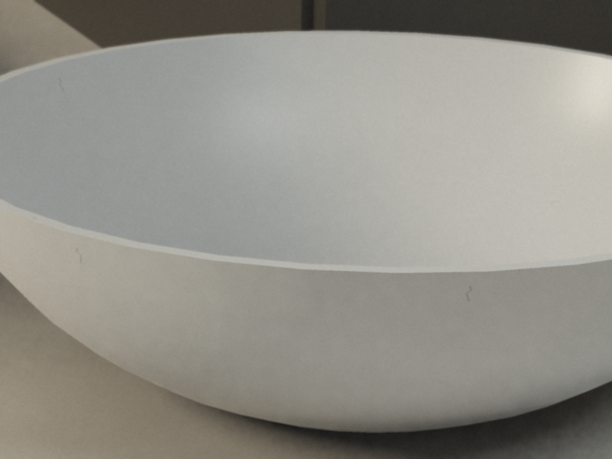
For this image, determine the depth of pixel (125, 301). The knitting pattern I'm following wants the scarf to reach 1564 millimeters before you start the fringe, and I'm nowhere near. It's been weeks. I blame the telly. 394 millimeters
